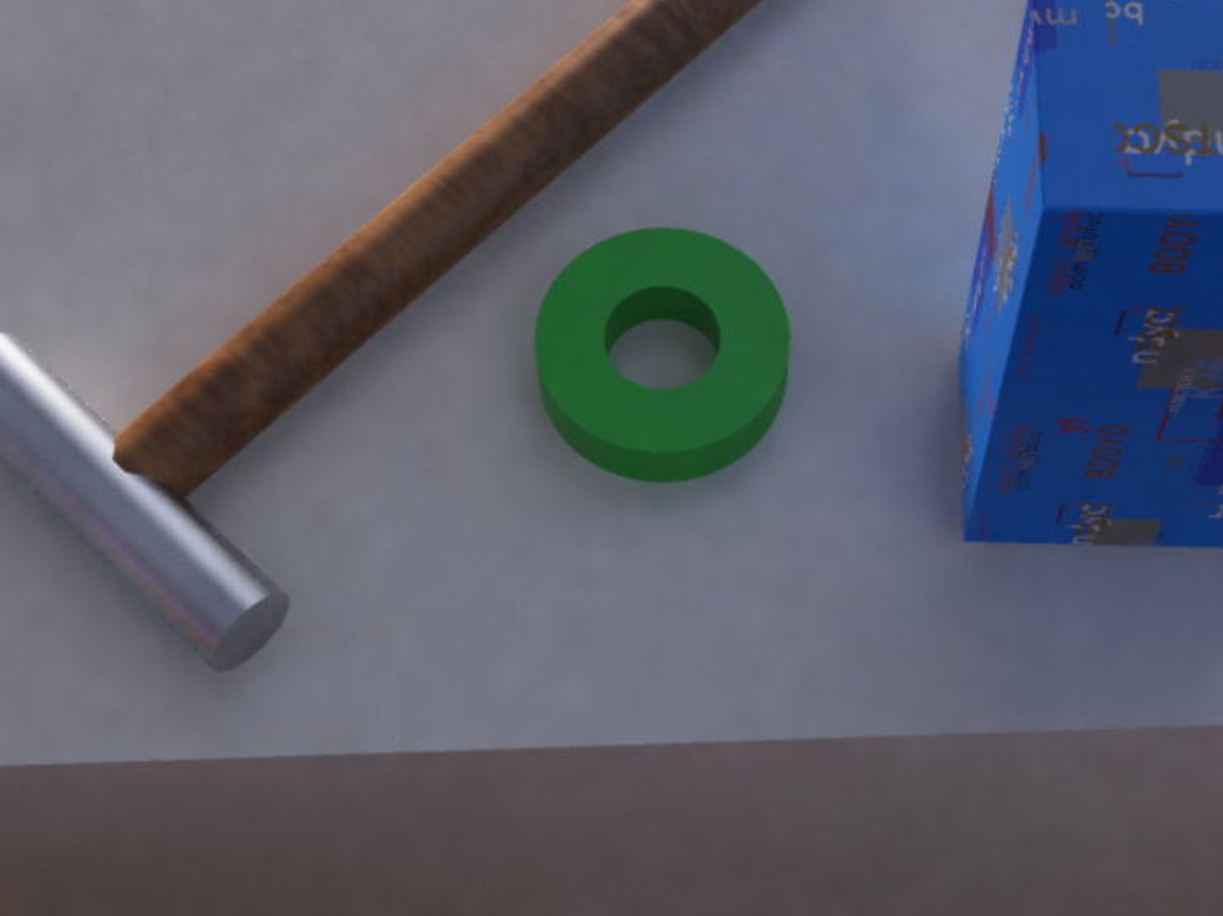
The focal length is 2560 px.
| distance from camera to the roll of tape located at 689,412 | 0.688 meters. |
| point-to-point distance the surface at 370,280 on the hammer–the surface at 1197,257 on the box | 0.246 meters. |
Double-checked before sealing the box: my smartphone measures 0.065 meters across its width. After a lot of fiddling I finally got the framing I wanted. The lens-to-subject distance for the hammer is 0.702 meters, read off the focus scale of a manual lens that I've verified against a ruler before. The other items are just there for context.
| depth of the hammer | 0.702 meters. |
